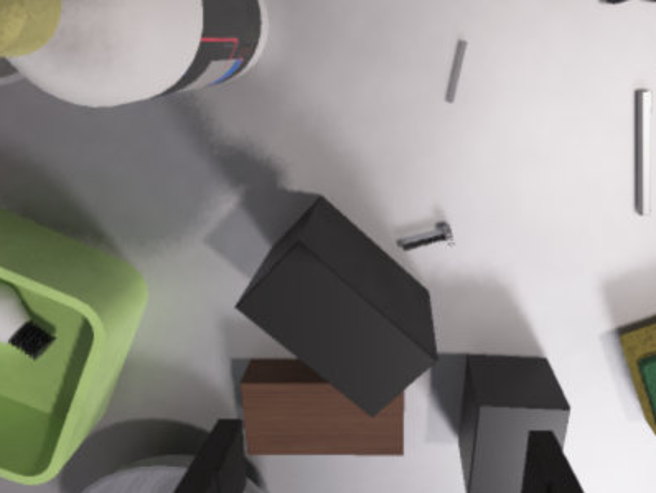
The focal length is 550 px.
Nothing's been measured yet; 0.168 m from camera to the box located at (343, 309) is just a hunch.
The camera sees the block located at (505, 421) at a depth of 0.282 m.
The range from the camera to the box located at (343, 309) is 0.242 m.
